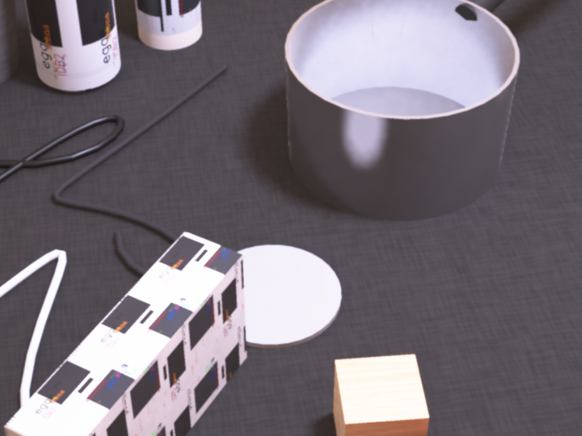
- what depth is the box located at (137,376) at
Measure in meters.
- 0.649 metres.
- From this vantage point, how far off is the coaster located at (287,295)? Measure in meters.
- 0.819 metres.
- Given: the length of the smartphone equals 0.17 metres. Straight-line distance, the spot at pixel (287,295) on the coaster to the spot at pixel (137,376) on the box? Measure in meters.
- 0.191 metres.
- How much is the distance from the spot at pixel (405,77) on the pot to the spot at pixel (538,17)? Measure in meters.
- 0.171 metres.
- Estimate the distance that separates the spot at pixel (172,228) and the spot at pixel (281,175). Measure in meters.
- 0.099 metres.
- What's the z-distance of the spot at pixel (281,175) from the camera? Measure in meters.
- 0.92 metres.
